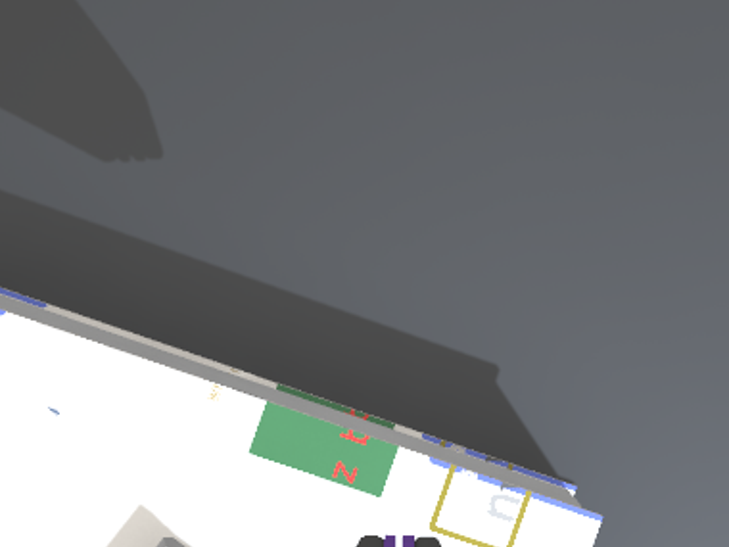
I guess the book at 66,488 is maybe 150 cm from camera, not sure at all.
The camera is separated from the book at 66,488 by 18.3 cm.
